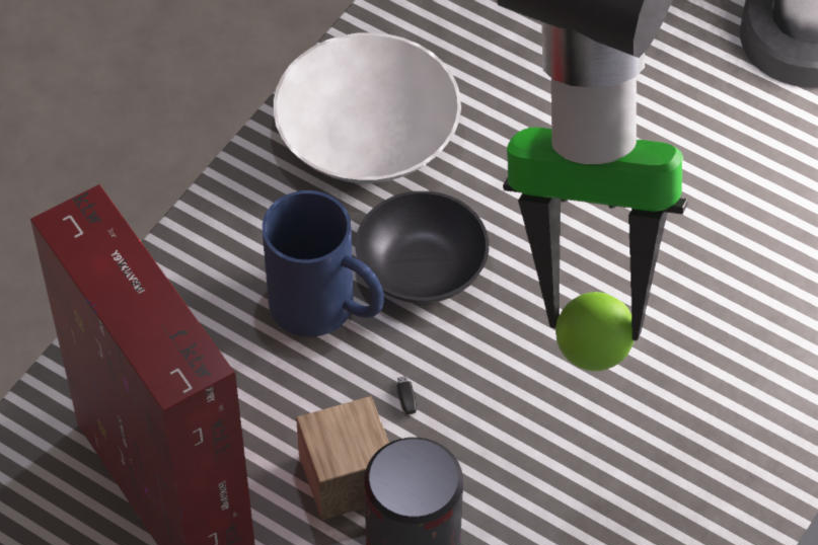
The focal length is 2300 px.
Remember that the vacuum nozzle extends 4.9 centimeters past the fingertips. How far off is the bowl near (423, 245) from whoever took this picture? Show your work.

Real size ≈ 9.9 cm
Opposite edges: (379, 281), (469, 207)
Apparent size = √((469 − 379)² + (281 − 207)²) = 117 px
Distance from the camera = focal length × real size / apparent size = 2300 × 9.9 / 117 = 194.6 cm
